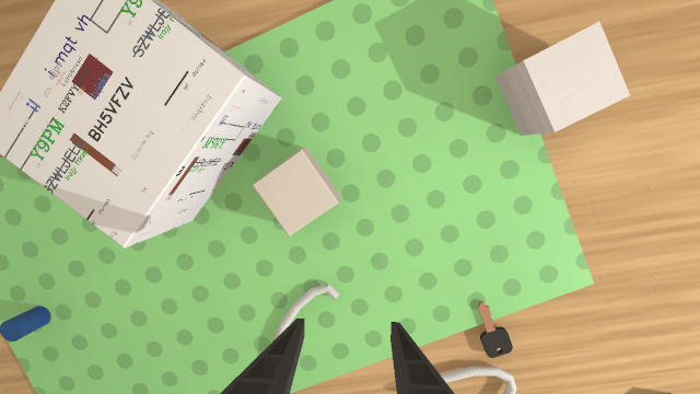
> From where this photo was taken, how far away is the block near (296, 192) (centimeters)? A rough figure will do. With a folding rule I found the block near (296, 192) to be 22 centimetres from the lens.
22 centimetres.
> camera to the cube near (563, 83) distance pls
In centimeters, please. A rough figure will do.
Around 19 centimetres.
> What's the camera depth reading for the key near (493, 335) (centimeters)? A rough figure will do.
Around 25 centimetres.
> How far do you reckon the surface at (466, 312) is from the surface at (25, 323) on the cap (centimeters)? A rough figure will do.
Around 31 centimetres.
